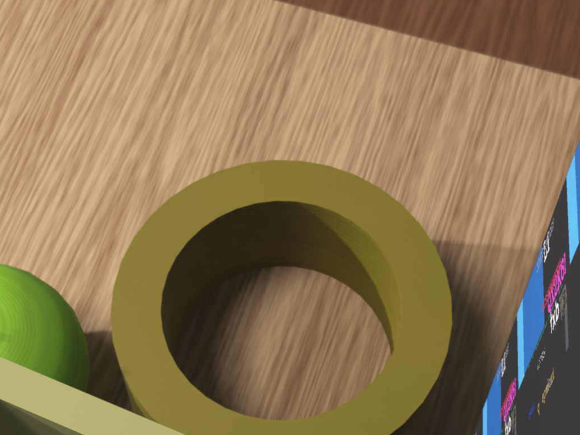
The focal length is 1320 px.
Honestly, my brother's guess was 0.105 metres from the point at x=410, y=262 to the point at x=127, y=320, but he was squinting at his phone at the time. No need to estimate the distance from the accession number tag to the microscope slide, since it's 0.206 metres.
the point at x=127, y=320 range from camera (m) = 0.413
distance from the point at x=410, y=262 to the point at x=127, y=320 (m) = 0.092
